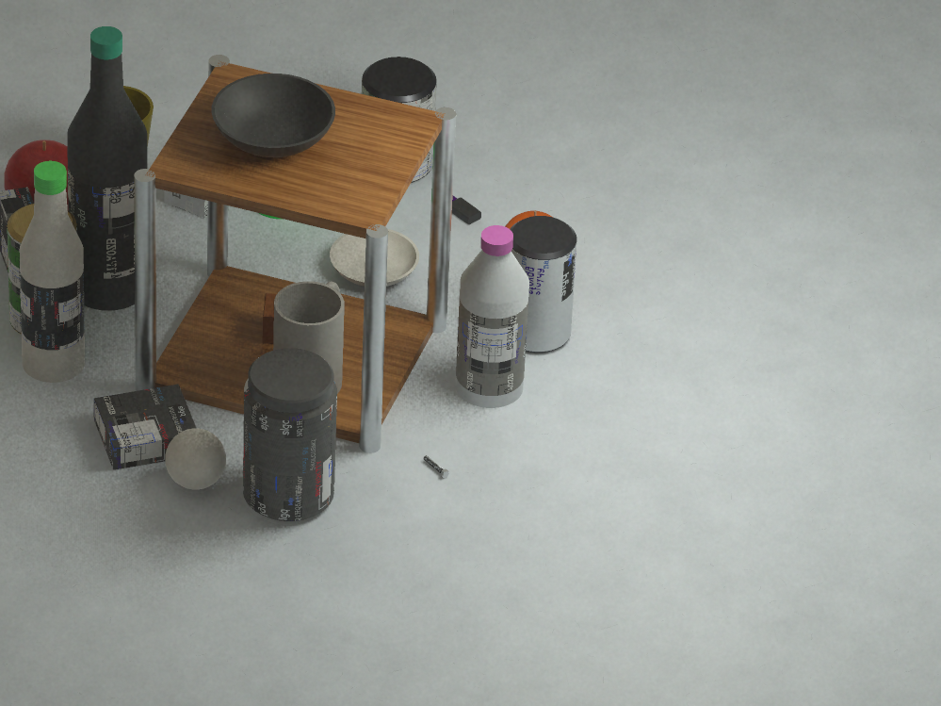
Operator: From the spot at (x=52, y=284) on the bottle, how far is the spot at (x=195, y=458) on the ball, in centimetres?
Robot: 22 cm
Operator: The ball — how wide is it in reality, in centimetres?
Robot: 6 cm
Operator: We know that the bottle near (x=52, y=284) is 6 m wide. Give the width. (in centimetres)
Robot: That 6 m doesn't fit this picture. I'd estimate 6 cm.
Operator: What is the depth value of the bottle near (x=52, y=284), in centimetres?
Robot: 482 cm
